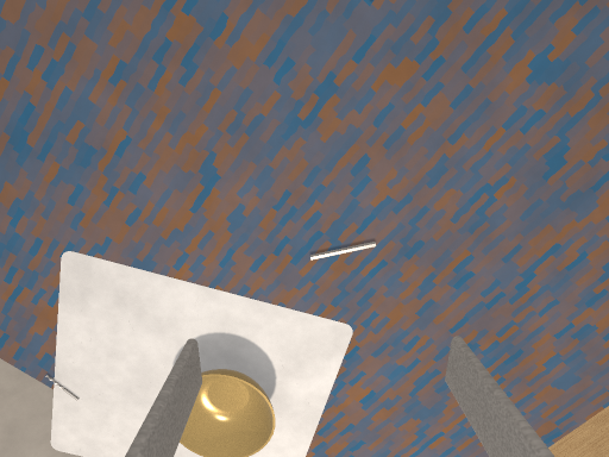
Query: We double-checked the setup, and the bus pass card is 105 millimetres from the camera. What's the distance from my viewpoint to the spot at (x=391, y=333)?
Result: ~419 millimetres
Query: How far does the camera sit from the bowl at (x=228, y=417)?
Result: ~461 millimetres
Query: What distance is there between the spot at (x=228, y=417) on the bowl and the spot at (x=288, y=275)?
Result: ~248 millimetres
